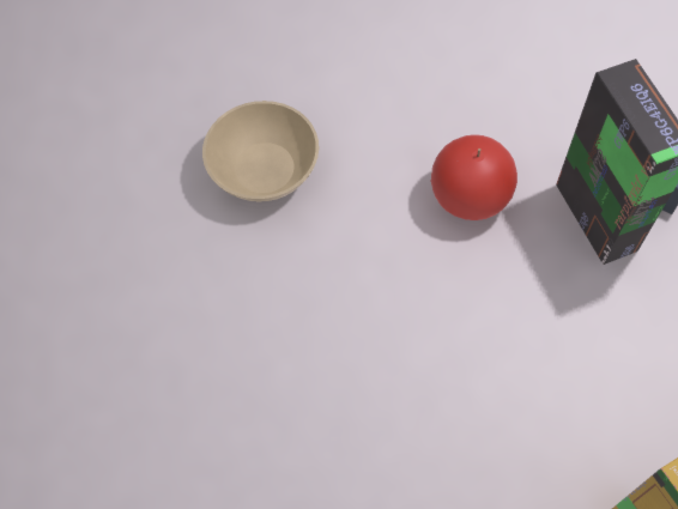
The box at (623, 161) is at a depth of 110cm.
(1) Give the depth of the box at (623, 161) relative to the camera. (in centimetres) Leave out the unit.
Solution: 110
